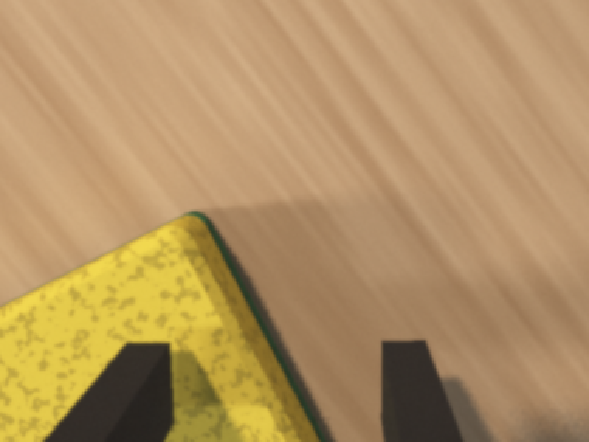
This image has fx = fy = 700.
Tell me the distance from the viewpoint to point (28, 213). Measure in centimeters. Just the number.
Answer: 14.7
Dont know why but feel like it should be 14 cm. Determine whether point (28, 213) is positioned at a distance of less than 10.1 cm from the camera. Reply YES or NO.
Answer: NO.
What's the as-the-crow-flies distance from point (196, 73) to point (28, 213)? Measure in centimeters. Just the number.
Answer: 4.5
